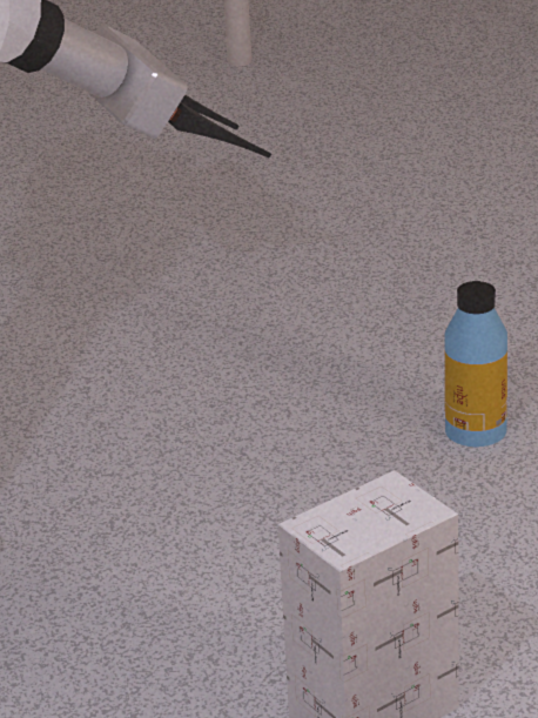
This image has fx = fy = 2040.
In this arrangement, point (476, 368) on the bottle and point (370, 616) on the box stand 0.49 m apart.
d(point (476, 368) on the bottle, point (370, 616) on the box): 0.49 m.
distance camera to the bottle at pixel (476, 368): 2.1 m.
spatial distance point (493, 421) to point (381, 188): 0.63 m.
